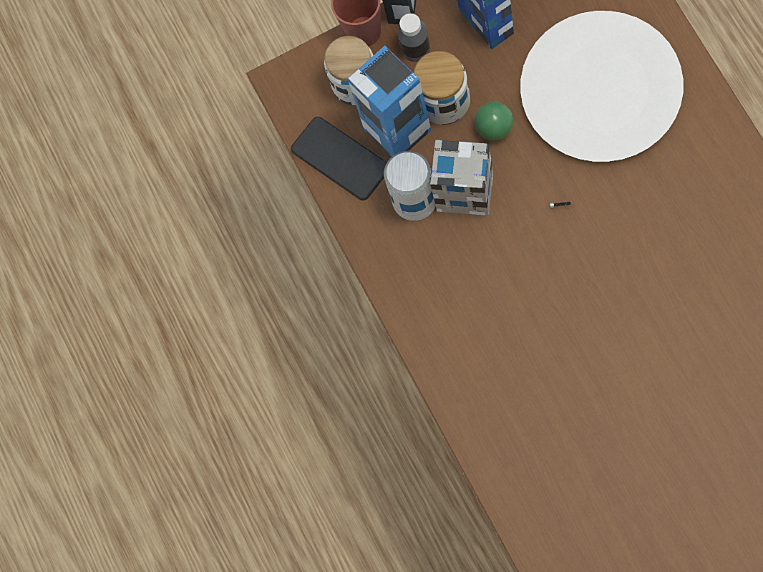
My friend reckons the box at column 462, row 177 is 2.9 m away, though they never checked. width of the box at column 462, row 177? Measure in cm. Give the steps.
Depth ≈ 270.2 cm
Endpoints: (431, 175), (491, 179)
Span in the image = √((491 − 431)² + (179 − 175)²) = 60 px
Focal length ≈ 1920 px
Real span = depth × span in the image ÷ focal length = 270.2 × 60 ÷ 1920 = 8.4 cm
